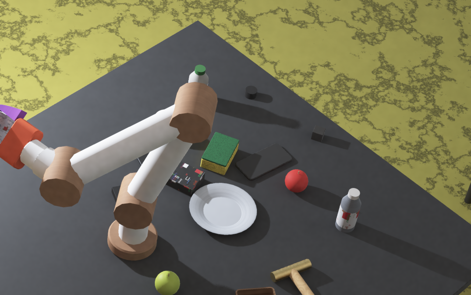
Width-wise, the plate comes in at 0.2 m.
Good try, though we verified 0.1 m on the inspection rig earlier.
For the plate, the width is 0.1 m.
